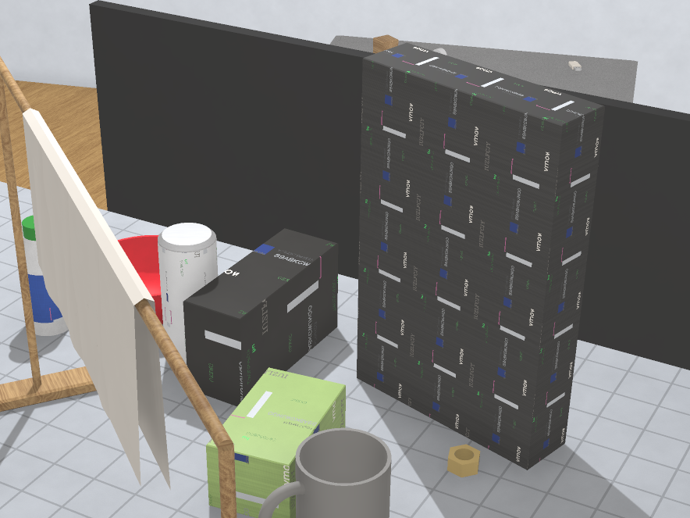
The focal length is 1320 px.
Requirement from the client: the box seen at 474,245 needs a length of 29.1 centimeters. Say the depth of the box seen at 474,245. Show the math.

Real size ≈ 31.7 cm
Edge pixels: (443, 424), (485, 68)
Size in the image = √((485 - 443)² + (424 - 68)²) = 358 px
Distance from the camera = focal length × real size / size in the image = 1320 × 31.7 / 358 = 116.9 cm
